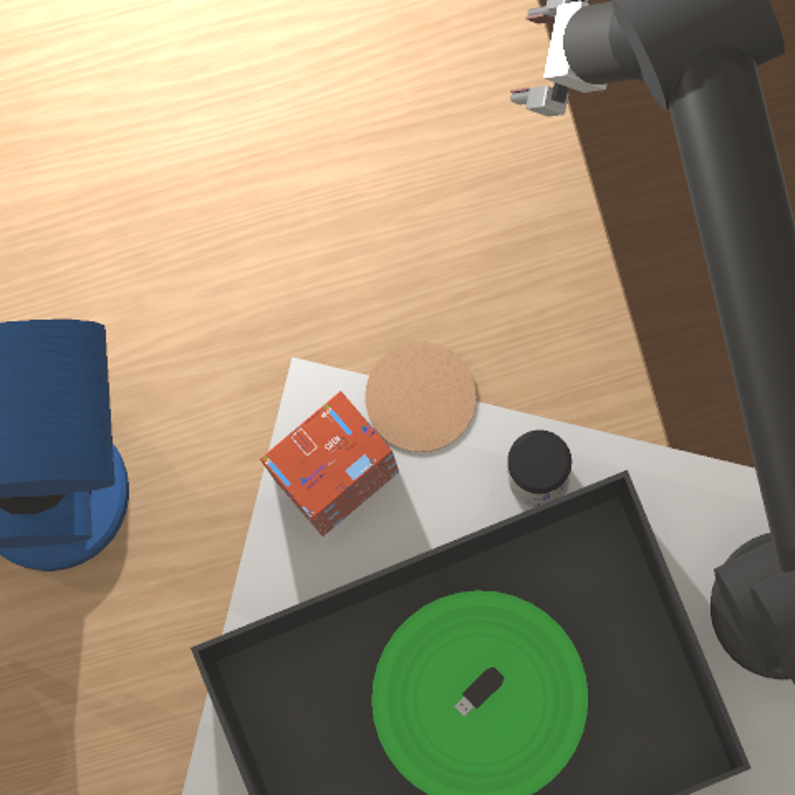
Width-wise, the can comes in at 5 centimetres.
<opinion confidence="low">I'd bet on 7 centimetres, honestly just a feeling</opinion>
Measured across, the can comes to 5 centimetres.
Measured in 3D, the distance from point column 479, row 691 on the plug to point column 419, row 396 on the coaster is 26 centimetres.
